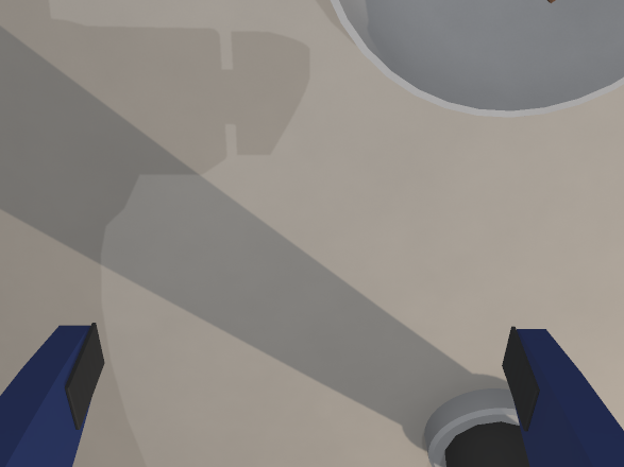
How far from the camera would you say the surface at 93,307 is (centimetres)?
41.6

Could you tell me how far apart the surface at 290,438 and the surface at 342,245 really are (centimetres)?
18.3

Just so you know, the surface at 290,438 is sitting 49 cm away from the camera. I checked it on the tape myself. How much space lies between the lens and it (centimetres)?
49

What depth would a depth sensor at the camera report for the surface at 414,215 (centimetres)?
37.7

